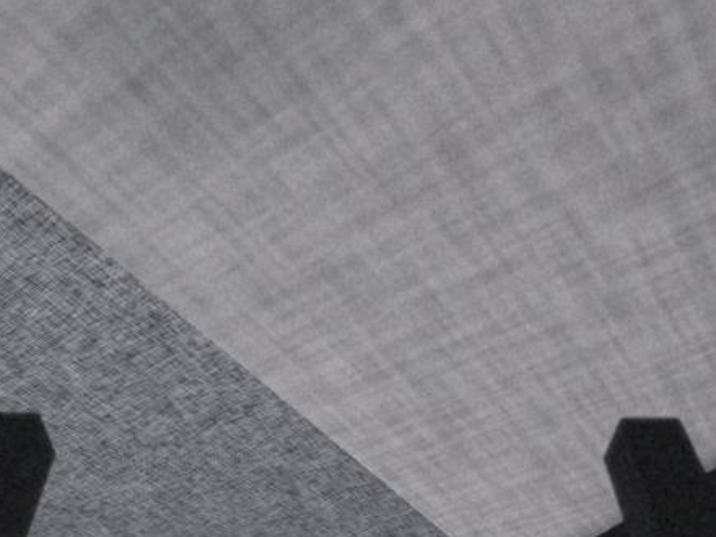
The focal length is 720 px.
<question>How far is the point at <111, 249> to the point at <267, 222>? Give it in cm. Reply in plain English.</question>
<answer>It's about 3.1 centimetres.</answer>
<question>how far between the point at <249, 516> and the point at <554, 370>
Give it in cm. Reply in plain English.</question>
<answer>Looks like 143.1 centimetres.</answer>
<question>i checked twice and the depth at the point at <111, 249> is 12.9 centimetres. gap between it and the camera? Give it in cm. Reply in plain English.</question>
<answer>According to the information above, 12.9 centimetres.</answer>
